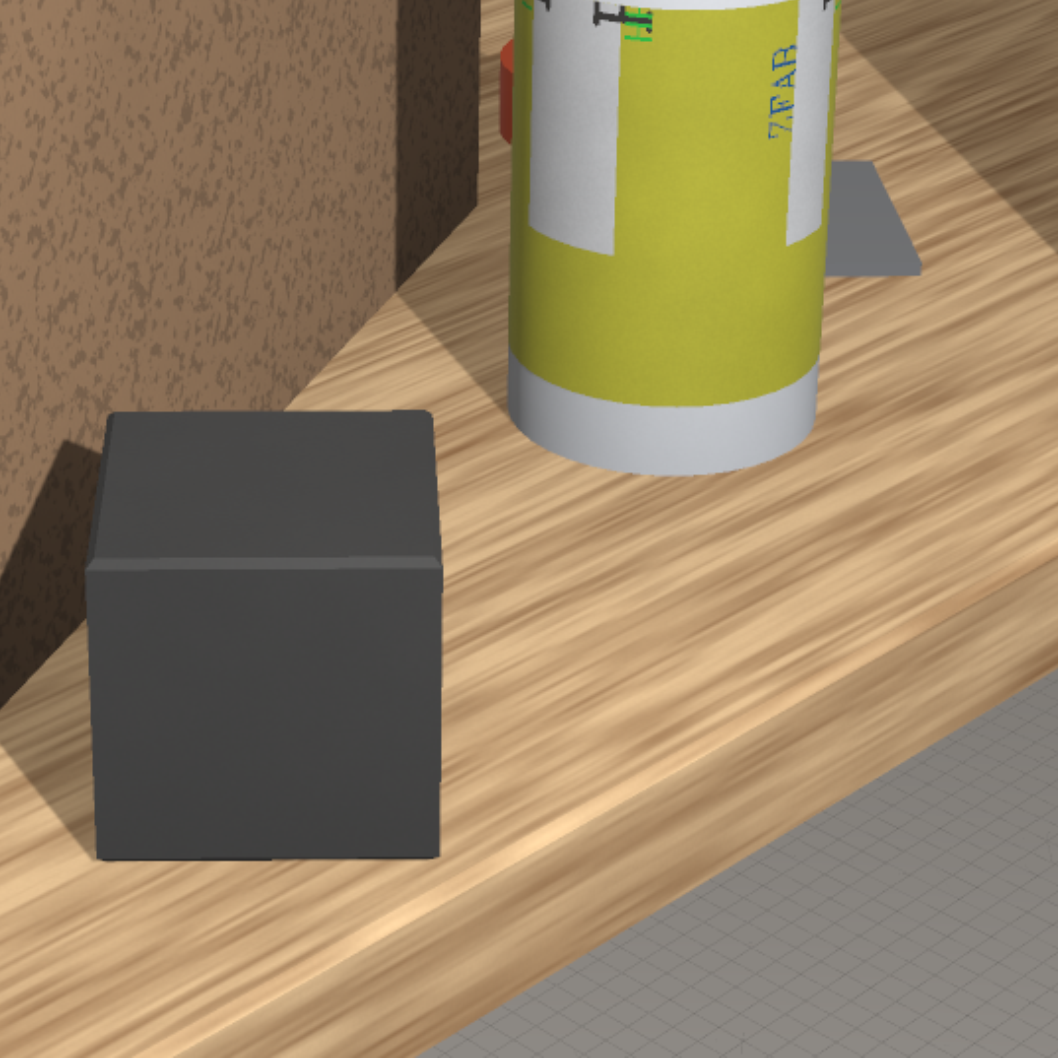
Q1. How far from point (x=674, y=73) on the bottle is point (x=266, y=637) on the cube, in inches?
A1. 6.3

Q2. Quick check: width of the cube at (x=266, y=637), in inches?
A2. 2.1

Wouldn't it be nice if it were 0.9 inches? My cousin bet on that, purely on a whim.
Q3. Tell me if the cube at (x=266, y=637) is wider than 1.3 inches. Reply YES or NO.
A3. YES.

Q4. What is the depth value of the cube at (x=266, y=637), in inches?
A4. 19.6

